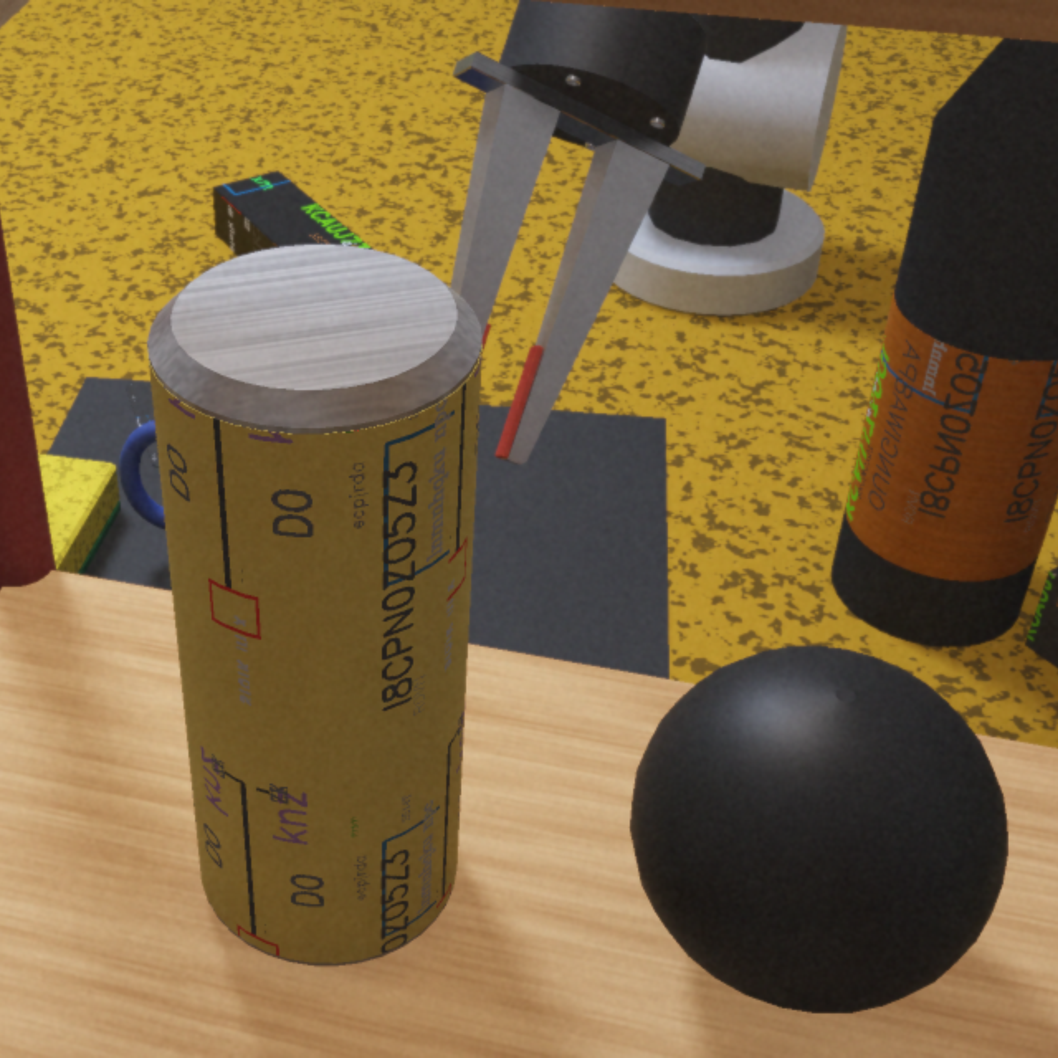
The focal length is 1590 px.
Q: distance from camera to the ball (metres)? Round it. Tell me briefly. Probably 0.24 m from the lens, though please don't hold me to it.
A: Close to 0.26 m.
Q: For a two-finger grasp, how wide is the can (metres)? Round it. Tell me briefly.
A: Maybe 0.05 m.
